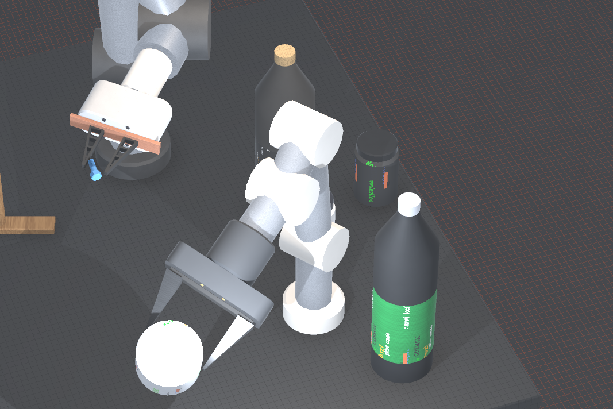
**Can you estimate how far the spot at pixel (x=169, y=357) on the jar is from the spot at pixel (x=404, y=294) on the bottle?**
about 0.36 meters

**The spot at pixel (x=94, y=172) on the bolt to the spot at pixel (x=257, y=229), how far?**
about 0.23 meters

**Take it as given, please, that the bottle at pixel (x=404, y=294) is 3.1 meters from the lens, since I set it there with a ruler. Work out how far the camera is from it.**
3.1 meters

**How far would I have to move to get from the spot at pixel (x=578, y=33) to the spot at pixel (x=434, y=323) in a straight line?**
about 2 meters

